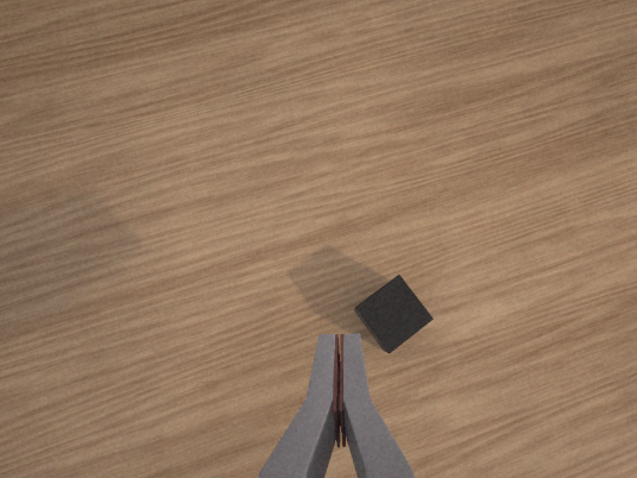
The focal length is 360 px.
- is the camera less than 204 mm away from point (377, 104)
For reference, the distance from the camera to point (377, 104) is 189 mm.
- yep
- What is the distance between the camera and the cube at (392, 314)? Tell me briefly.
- It's 141 mm away.
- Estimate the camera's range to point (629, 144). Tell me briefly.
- Depth: 174 mm.
